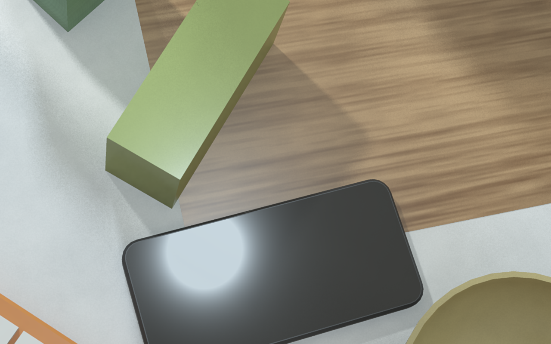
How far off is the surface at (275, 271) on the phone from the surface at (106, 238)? 91 mm
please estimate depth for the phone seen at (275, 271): 565 mm
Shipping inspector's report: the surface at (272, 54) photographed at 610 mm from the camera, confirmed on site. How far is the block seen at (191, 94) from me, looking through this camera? 537 mm
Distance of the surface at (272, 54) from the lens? 610 mm
